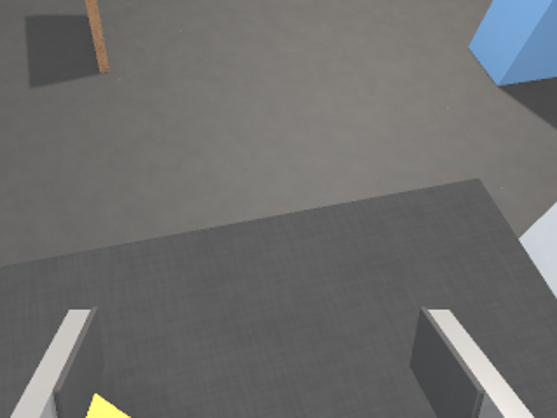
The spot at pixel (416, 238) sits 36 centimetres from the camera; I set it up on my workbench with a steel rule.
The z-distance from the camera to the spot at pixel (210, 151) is 124.1 centimetres.
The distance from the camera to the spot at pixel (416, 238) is 36 centimetres.
